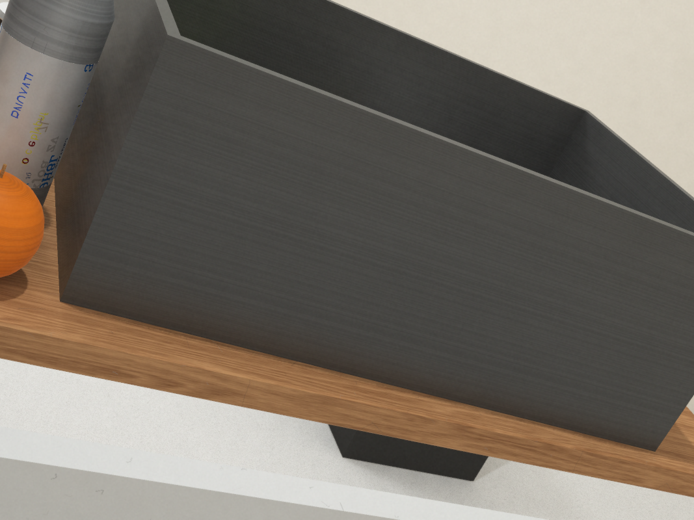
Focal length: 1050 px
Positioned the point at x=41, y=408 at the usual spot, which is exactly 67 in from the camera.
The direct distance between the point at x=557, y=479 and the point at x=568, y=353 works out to 64 in.
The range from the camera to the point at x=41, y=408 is 67 in.
